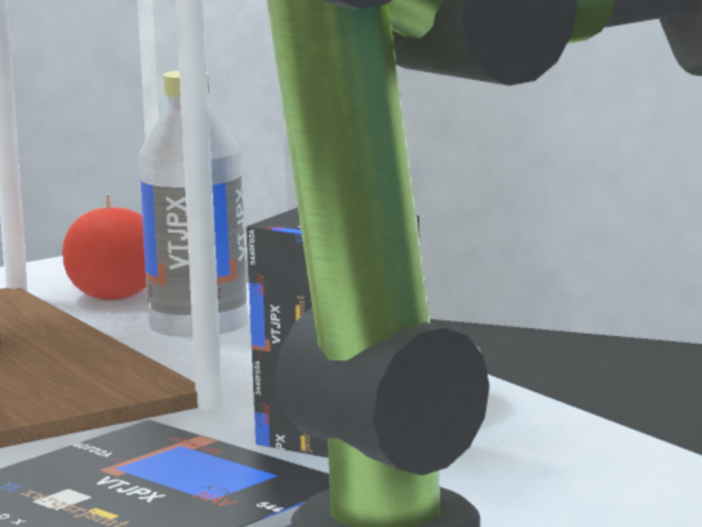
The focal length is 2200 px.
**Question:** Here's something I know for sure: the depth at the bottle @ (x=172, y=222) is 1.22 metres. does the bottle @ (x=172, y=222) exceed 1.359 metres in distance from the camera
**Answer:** No.

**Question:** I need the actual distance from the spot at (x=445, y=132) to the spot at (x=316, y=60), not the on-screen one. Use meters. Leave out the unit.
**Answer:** 2.782

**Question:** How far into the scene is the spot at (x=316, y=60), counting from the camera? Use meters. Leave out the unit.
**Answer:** 0.801

